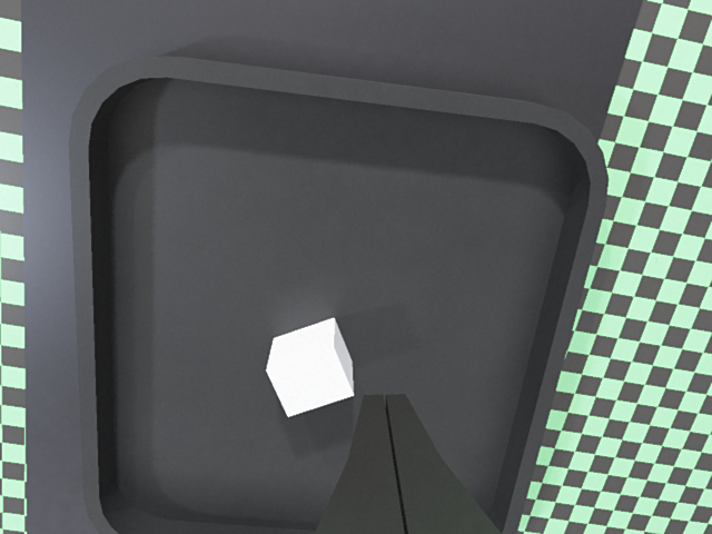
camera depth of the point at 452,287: 27.4 cm.
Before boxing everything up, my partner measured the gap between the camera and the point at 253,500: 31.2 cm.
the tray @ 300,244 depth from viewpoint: 26.4 cm.
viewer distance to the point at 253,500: 31.2 cm.
